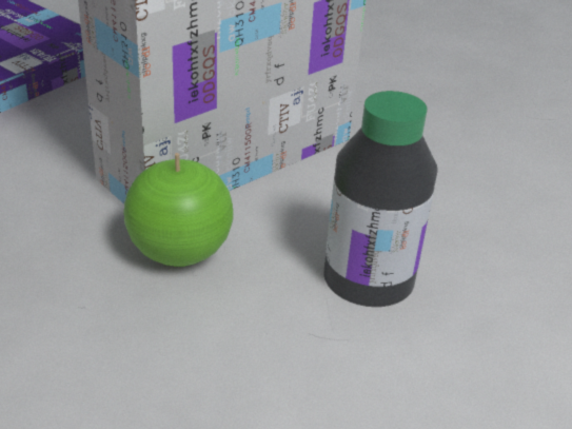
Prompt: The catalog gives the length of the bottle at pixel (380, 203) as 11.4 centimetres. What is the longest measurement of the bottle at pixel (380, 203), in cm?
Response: 11.4 cm

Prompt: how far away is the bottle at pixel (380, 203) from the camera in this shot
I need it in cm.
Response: 41.1 cm

